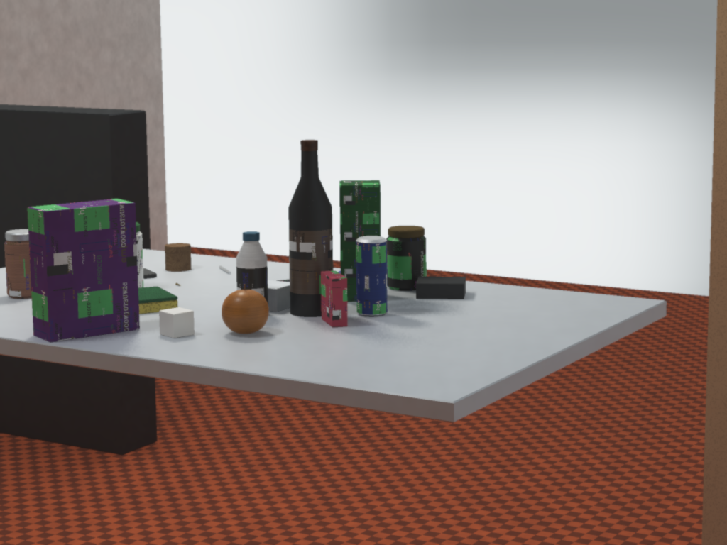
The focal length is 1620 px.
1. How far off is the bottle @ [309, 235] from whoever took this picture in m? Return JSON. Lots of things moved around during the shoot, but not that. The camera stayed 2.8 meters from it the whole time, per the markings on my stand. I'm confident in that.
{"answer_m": 2.8}
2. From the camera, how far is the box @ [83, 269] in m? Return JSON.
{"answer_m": 2.66}
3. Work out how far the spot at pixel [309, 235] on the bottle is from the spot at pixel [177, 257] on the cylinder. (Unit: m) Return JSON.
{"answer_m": 0.55}
